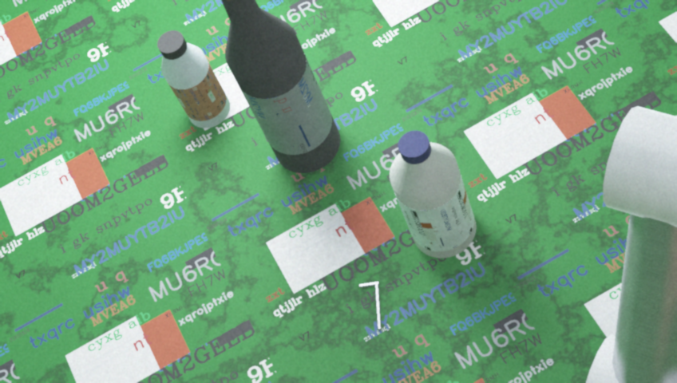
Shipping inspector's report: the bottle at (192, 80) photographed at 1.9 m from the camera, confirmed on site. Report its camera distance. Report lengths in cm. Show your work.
Depth = 190.0 cm (as stated)
So the depth is 190.0 cm.
